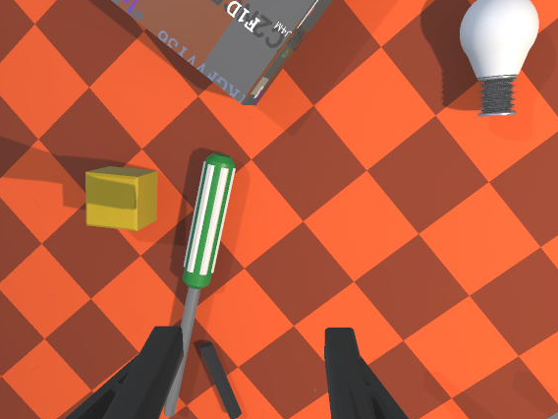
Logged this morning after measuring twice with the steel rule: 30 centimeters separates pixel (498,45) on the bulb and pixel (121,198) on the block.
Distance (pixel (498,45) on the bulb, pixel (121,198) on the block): 30 centimeters.
